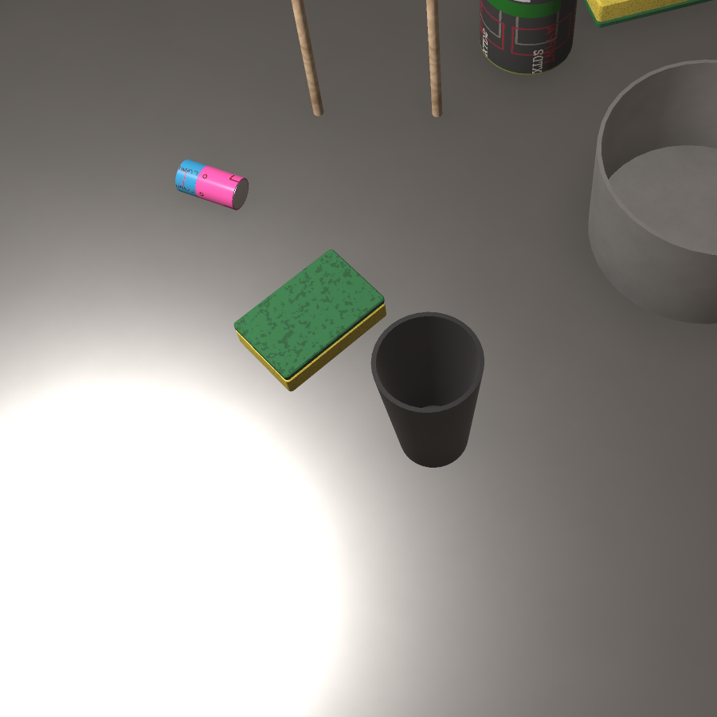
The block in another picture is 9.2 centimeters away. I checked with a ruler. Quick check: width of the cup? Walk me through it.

Depth ≈ 66.8 cm
Endpoints: (374, 377), (477, 399)
Apparent size = sqrt((477 - 374)^2 + (399 - 377)^2) = 105 px
Focal length ≈ 1090 px
Physical size = depth * apparent size / focal length = 66.8 * 105 / 1090 = 6.4 cm
